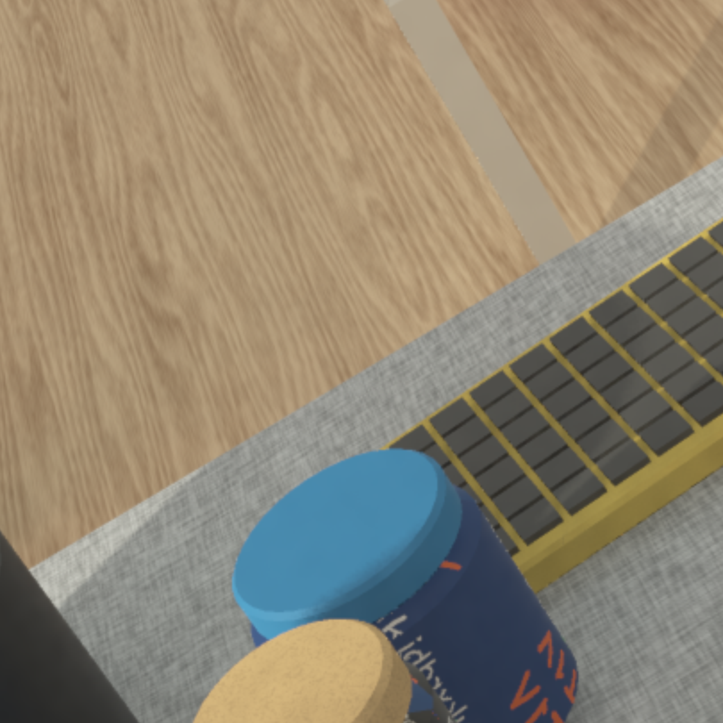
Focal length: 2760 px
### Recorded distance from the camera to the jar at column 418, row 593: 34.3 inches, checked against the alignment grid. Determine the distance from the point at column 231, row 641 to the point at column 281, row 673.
11.6 inches.

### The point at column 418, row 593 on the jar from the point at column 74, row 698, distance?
6.1 inches.

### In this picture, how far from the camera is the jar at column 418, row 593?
34.3 inches.

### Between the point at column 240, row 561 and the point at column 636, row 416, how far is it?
7 inches.

